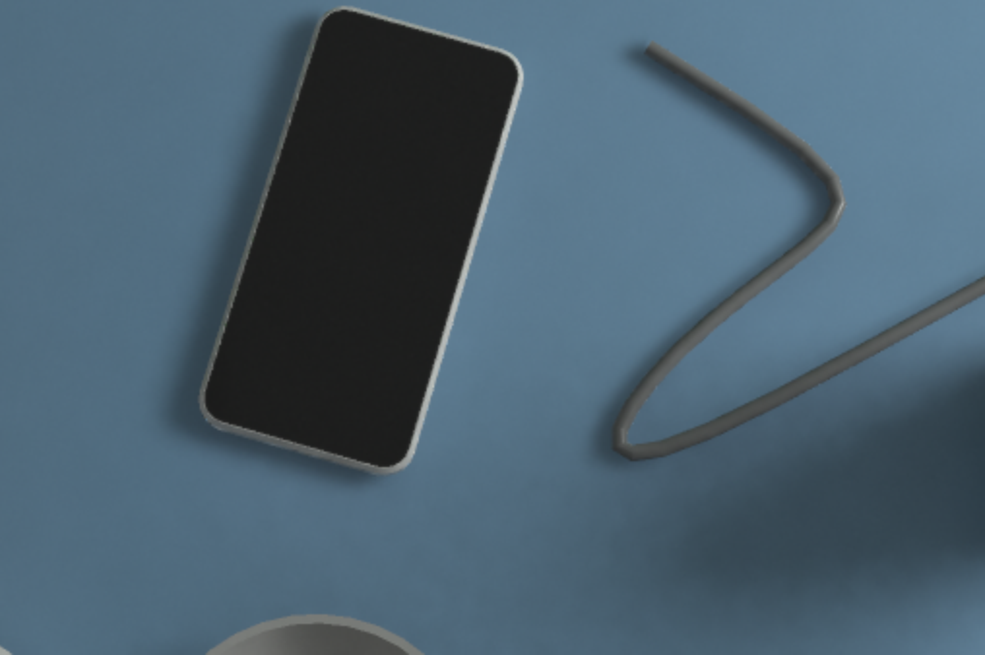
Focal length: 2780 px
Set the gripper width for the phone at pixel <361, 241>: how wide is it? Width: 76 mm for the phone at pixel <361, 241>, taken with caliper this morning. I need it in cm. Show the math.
Physical size ~ 7.6 cm (given)
Answer: 7.6 cm
